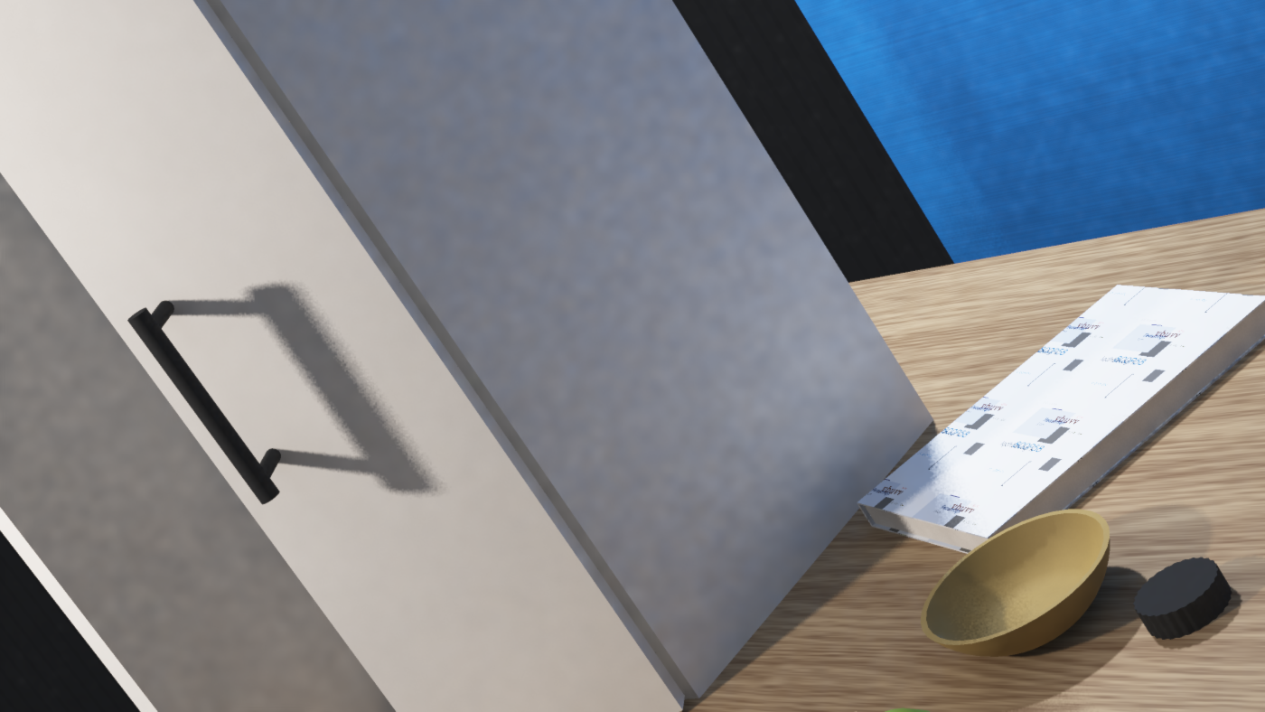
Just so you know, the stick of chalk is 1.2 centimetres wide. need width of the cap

About 3.9 centimetres.

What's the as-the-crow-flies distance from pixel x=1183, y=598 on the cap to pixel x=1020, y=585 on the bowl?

About 12.1 centimetres.

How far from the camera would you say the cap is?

About 103 centimetres.

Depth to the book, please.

About 124.5 centimetres.

